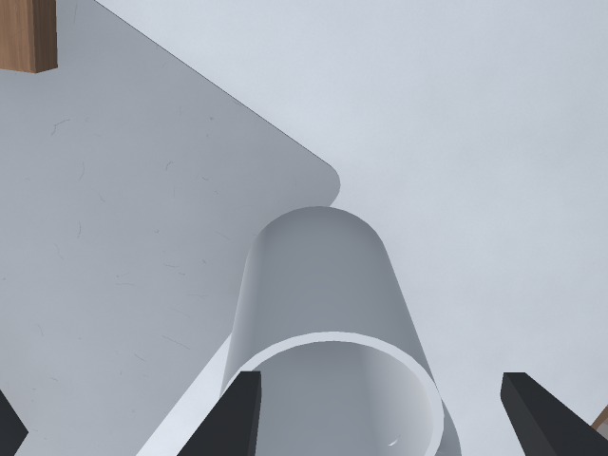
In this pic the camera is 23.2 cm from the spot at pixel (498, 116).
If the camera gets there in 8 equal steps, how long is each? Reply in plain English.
Going by the figure you gave, it's 2.9 cm.
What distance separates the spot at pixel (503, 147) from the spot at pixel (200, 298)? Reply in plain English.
15.3 cm
